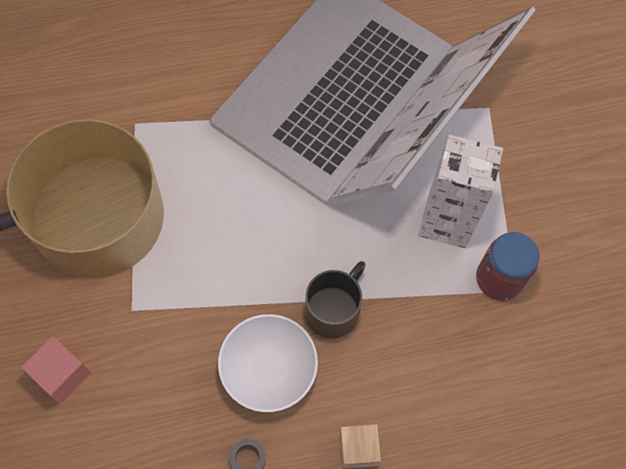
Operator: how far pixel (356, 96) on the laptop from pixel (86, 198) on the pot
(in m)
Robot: 0.44
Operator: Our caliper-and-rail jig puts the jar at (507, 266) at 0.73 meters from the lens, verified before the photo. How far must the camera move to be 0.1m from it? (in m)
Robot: 0.63
